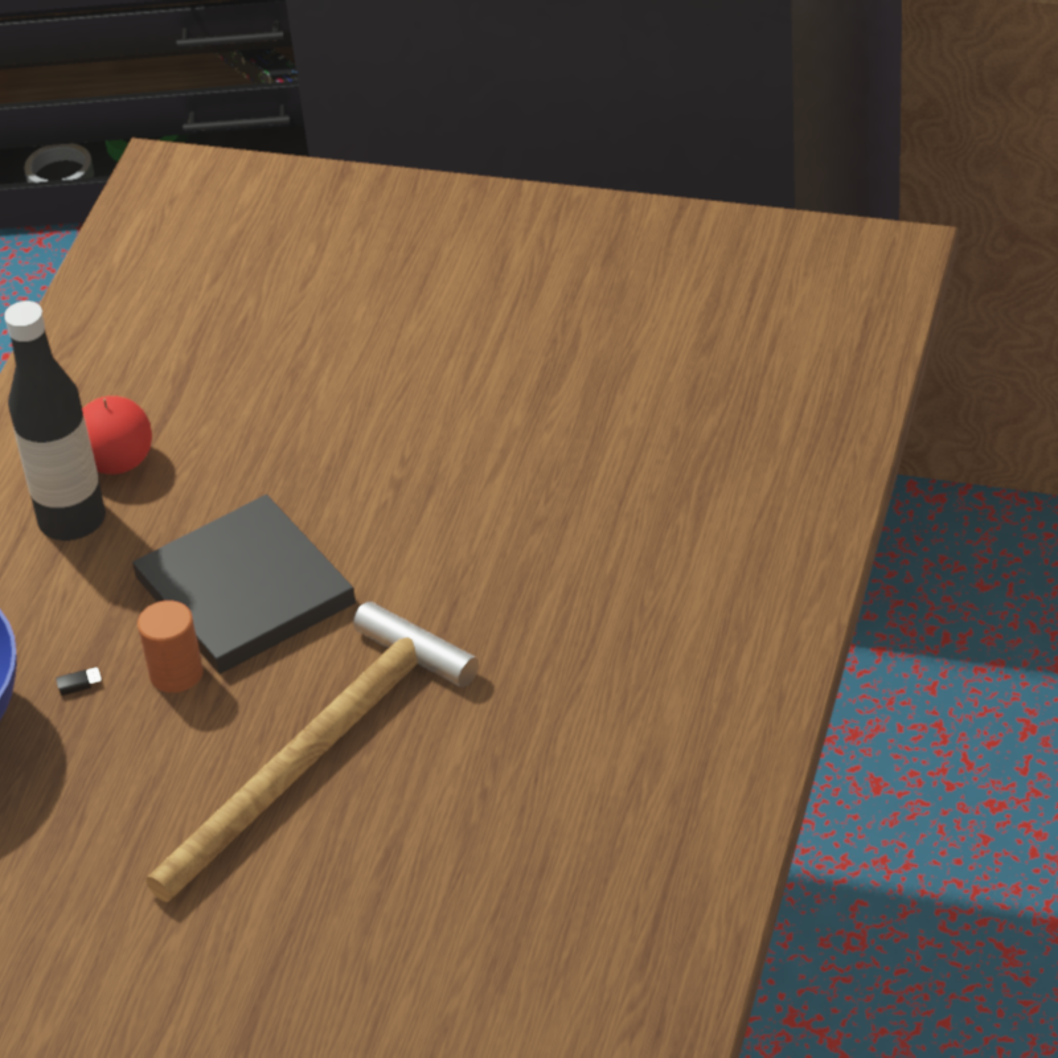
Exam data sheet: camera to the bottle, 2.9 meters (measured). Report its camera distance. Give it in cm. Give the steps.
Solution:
Depth = 290.0 cm, as given
No estimate is needed, so the answer is 290.0 cm.
